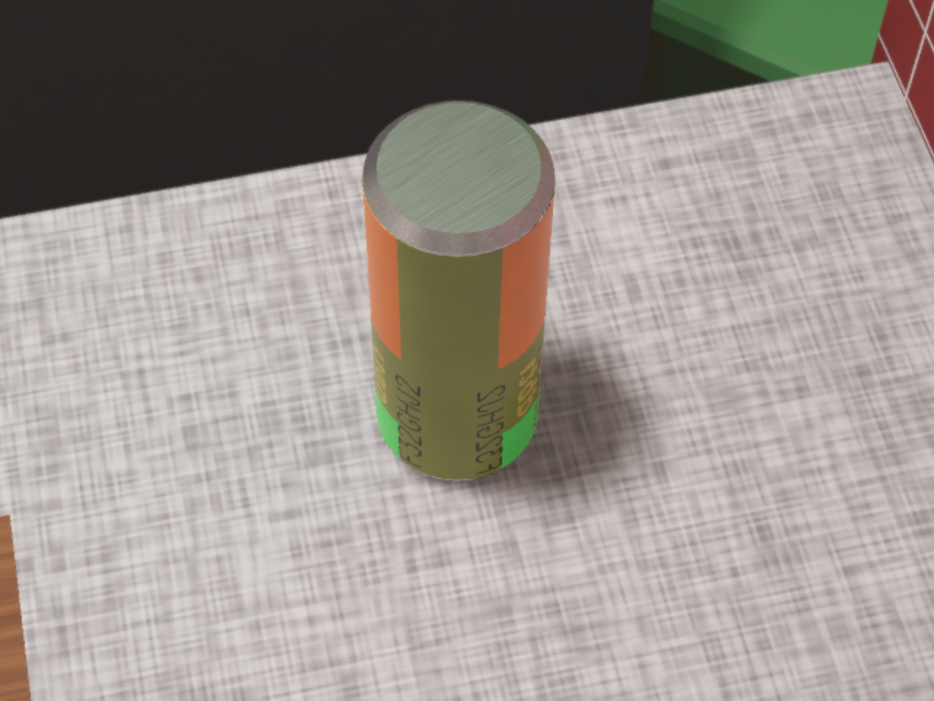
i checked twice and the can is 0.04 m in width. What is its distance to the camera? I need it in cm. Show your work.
Actual size ≈ 4.0 cm (from the question)
Endpoints: (369, 290), (546, 290)
Apparent size = 546 − 369 = 177 px
Focal length ≈ 1960 px
Distance = focal length × actual size / apparent size = 1960 × 4.0 / 177 = 44.3 cm
